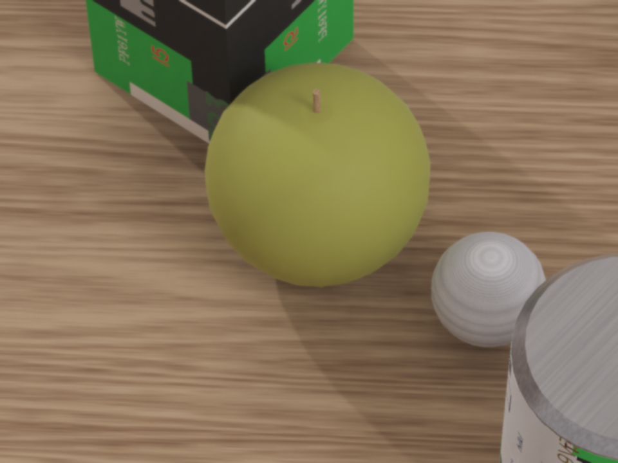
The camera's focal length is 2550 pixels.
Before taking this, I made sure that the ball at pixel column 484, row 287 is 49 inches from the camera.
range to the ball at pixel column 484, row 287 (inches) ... 49
